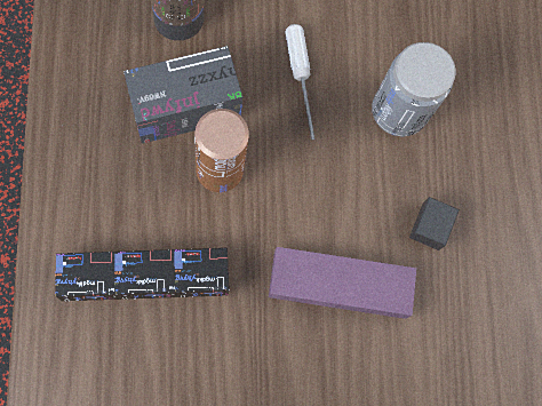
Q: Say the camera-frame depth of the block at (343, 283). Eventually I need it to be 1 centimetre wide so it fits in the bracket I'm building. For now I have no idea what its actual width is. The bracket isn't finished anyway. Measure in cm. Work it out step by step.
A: Physical size ≈ 5.5 cm
Edge pixels: (339, 308), (347, 257)
Size in the image = √((347 - 339)² + (308 - 257)²) = 52 px
Focal length ≈ 860 px
Depth = focal length × physical size / size in the image = 860 × 5.5 / 52 = 91.0 cm
